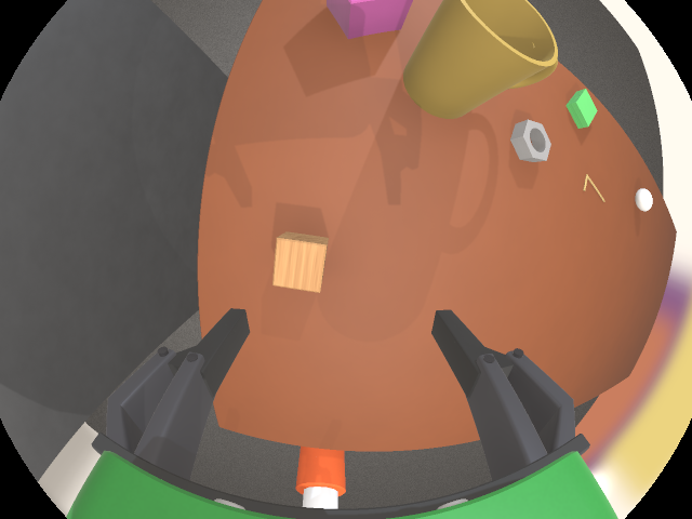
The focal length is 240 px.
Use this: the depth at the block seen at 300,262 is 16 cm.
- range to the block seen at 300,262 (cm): 16
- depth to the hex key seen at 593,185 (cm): 18
